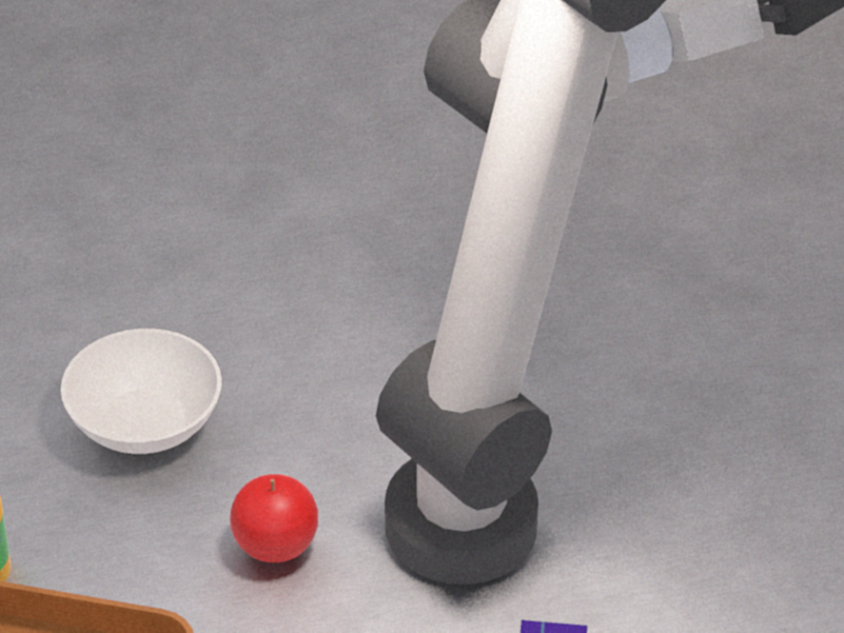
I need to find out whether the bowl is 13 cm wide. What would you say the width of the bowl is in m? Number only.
0.12

